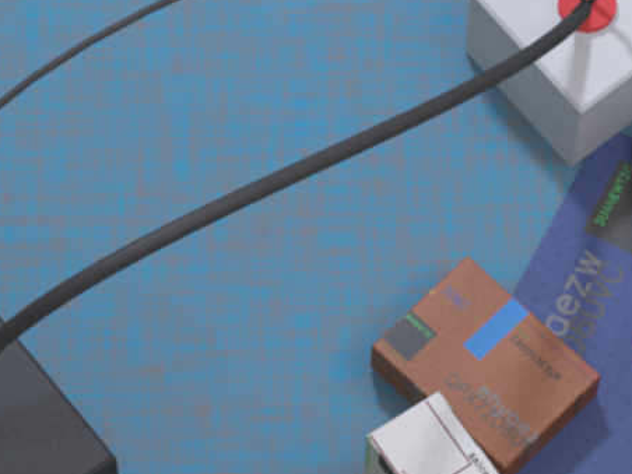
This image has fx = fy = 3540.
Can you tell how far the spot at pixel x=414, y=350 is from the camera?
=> 6 ft.
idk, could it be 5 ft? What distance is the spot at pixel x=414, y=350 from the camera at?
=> 6 ft.
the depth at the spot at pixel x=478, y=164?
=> 6 ft.
